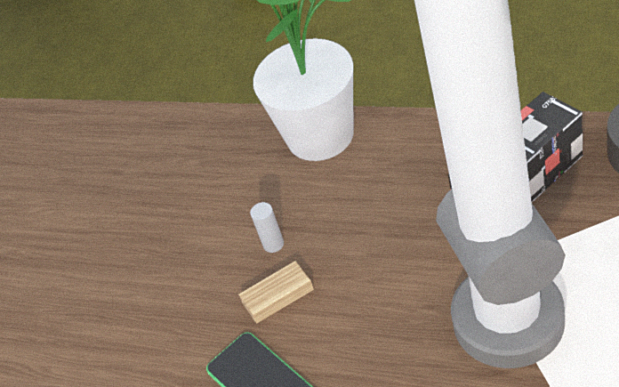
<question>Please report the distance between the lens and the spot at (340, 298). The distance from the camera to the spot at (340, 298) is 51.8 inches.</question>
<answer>The camera is separated from the spot at (340, 298) by 51.8 inches.</answer>
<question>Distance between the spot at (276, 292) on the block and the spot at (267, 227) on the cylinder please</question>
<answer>Between the spot at (276, 292) on the block and the spot at (267, 227) on the cylinder, the distance is 3.4 inches.</answer>
